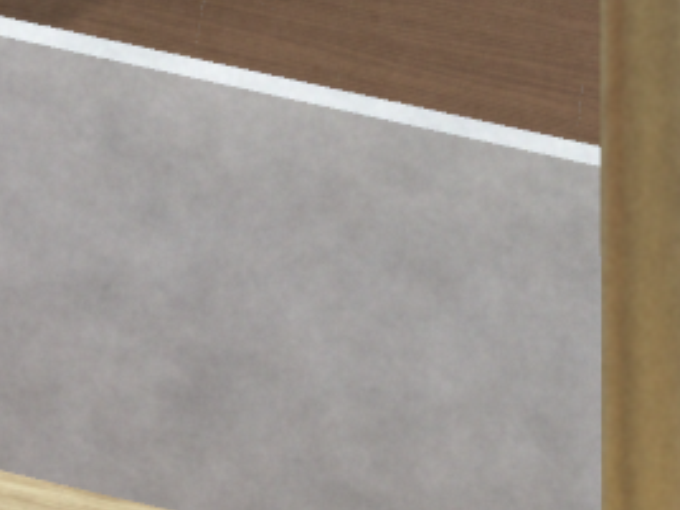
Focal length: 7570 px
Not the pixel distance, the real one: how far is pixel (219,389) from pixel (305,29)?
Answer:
about 1.93m
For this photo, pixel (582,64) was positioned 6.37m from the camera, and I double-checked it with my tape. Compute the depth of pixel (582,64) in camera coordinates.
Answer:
6.37m
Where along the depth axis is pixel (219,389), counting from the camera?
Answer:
about 4.48m
